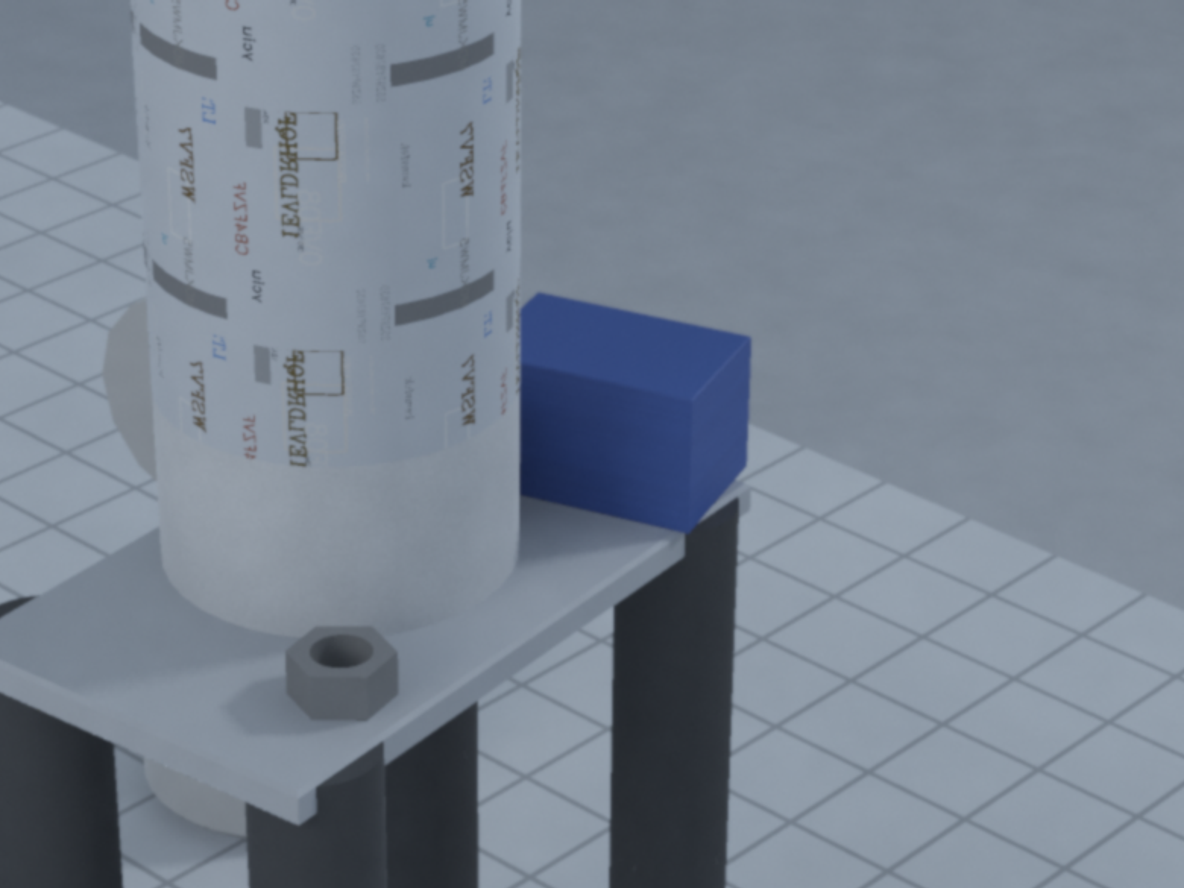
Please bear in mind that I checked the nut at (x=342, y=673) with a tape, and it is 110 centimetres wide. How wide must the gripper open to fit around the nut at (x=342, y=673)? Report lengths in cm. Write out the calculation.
110 centimetres can't be right, so I'll go by the picture.
Depth ~ 70.1 cm
Edge pixels: (286, 673), (396, 673)
Span in pixels = 396 - 286 = 110 px
Focal length ~ 3570 px
Physical span = depth * span in pixels / focal length = 70.1 * 110 / 3570 = 2.2 cm
